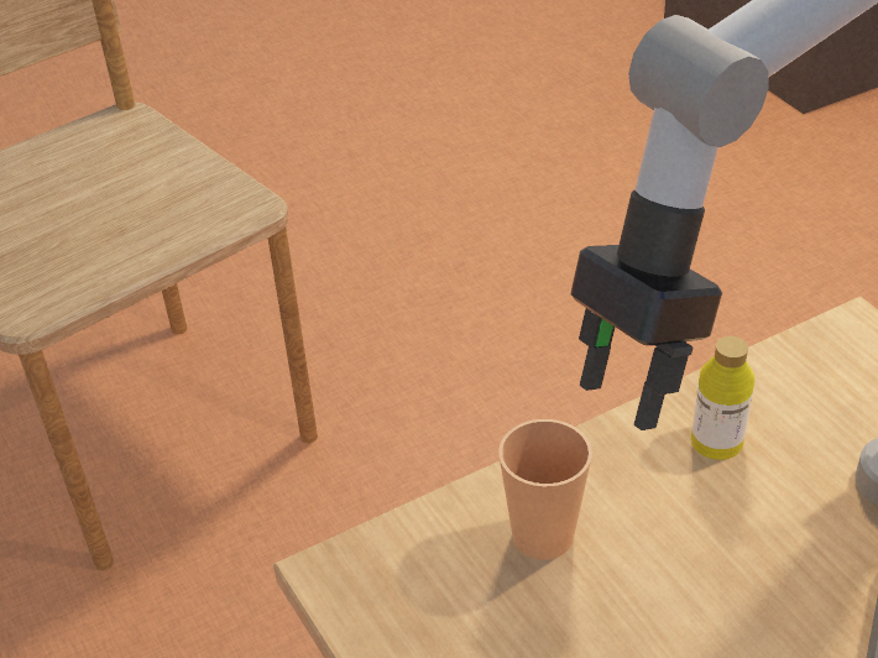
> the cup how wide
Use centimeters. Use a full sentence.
The width of the cup is 6.9 cm.
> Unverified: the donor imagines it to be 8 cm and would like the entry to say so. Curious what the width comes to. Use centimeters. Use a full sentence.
The width across the cup works out to 6.9 cm.
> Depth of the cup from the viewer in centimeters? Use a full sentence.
Seen from the camera, the cup lies at a depth of 106.8 cm.
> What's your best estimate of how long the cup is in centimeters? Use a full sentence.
The span of the cup along its longest direction is 12.2 cm.
